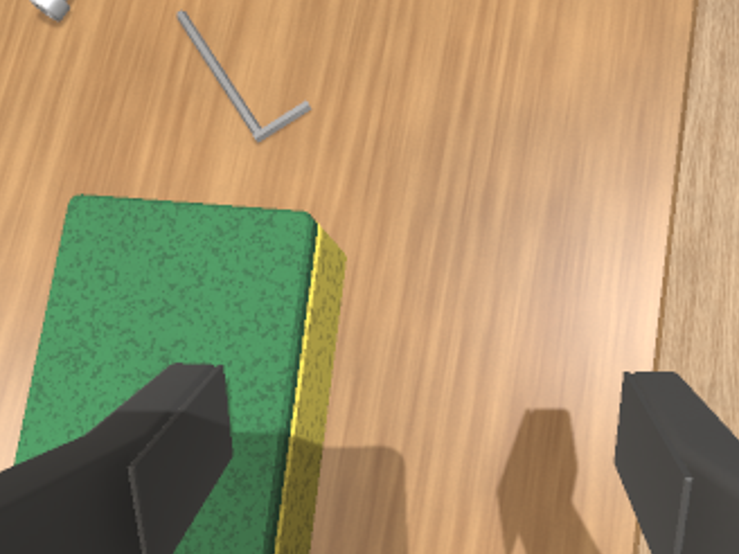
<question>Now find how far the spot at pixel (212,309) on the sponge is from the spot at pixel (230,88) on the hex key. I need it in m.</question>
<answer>0.081</answer>
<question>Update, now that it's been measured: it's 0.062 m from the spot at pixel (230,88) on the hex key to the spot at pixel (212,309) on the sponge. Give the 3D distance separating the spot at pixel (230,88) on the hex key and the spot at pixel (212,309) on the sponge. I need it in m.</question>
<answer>0.062</answer>
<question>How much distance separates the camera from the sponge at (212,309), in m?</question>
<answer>0.11</answer>
